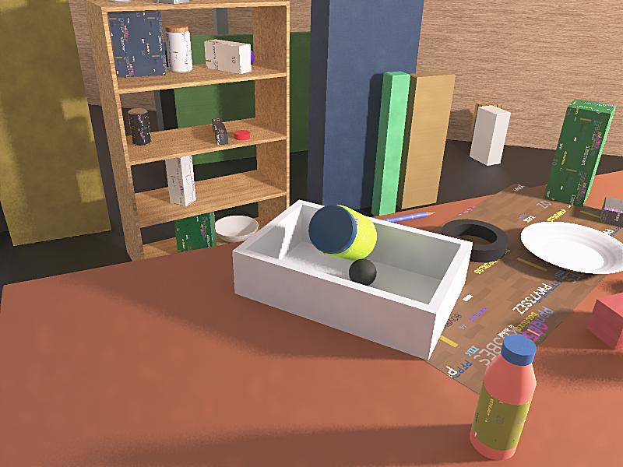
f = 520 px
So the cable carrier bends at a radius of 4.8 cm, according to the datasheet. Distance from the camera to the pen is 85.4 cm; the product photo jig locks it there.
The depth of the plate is 78.4 cm.
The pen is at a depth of 85.4 cm.
